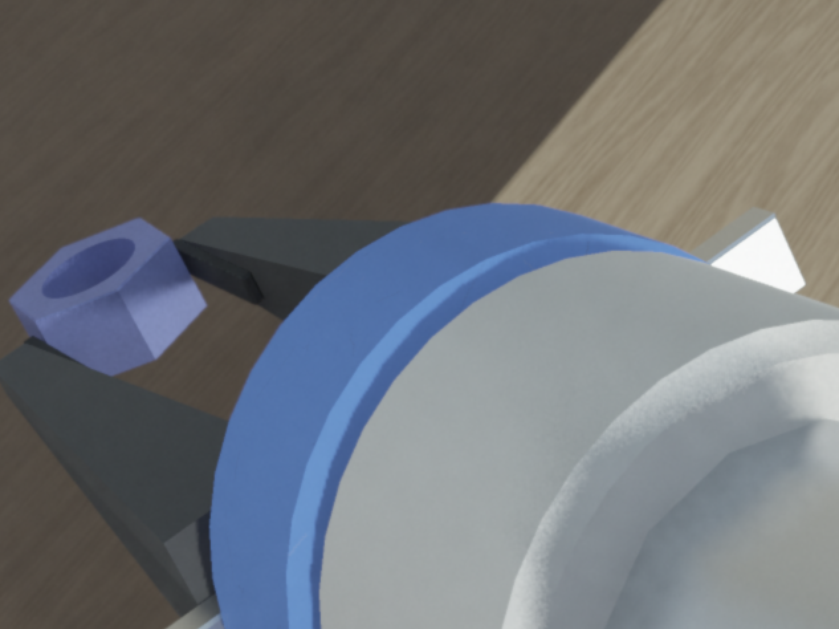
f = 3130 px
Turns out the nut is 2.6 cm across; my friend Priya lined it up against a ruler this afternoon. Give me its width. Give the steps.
Physical span = 2.6 cm (from the question)
No estimate is needed, so the answer is 2.6 cm.
